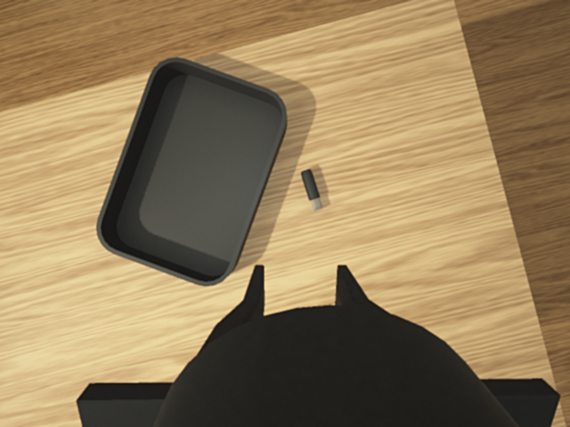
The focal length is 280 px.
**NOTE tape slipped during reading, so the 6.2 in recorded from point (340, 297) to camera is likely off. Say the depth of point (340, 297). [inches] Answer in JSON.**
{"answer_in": 5.1}

